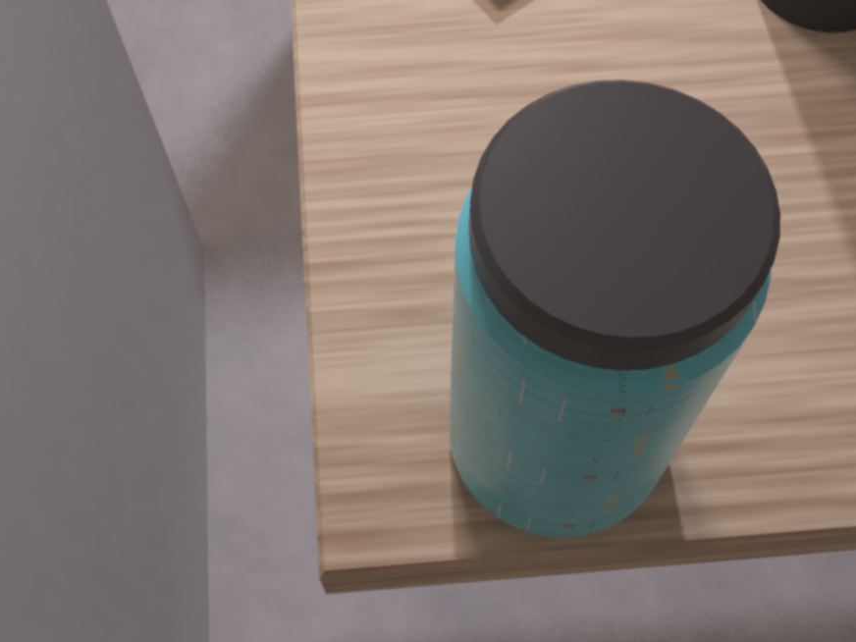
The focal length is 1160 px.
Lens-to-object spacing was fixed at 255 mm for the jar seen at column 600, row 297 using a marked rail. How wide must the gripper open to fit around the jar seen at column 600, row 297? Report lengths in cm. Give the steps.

Depth ≈ 25.5 cm (as stated)
Opposite edges: (454, 255), (733, 360)
Span in the image = sqrt((733 - 454)^2 + (360 - 255)^2) = 298 px
Actual span = depth * span in the image / focal length = 25.5 * 298 / 1160 = 6.6 cm
